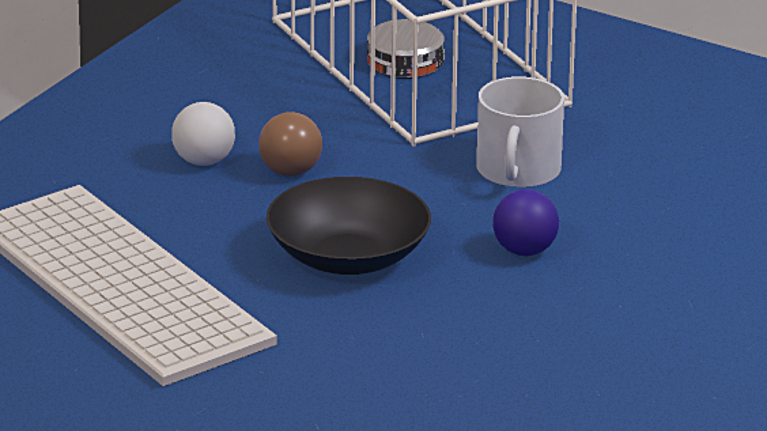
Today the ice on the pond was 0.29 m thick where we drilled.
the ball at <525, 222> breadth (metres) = 0.06
